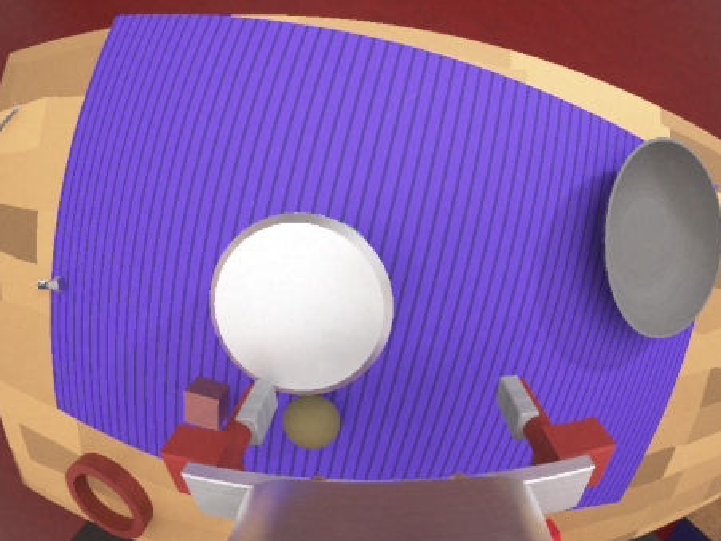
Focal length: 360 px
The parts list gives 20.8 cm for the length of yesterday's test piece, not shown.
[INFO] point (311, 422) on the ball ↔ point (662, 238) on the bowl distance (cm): 32.6
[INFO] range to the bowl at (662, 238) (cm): 24.2
